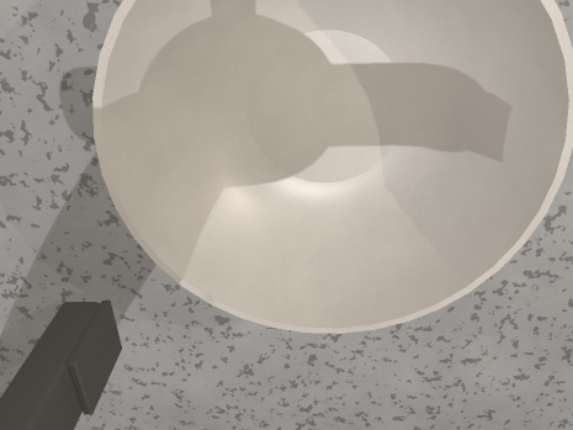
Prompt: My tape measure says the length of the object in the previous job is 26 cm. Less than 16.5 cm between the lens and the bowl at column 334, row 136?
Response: no

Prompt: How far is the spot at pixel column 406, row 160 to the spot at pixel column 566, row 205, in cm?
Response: 8.2 cm

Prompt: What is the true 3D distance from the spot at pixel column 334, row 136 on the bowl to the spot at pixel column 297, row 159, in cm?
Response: 2 cm

